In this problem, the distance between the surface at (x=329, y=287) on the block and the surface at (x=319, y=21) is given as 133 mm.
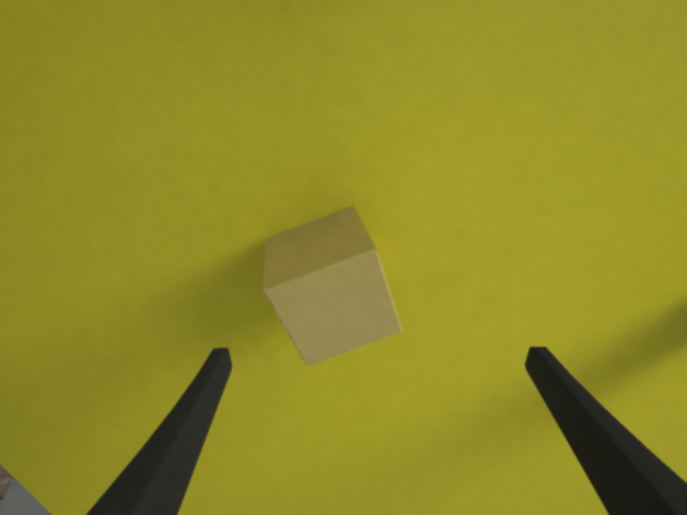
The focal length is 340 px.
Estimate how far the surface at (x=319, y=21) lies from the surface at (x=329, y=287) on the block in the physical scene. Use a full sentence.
In the real scene, the surface at (x=329, y=287) on the block and the surface at (x=319, y=21) are separated by 133 mm, point to point.
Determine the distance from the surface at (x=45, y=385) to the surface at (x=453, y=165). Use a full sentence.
Between the surface at (x=45, y=385) and the surface at (x=453, y=165), the distance is 330 mm.
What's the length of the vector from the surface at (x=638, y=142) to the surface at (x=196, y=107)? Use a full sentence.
The 3D distance between the surface at (x=638, y=142) and the surface at (x=196, y=107) comes to 286 mm.
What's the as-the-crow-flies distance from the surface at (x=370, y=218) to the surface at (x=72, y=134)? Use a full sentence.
A straight line from the surface at (x=370, y=218) to the surface at (x=72, y=134) would be 171 mm long.
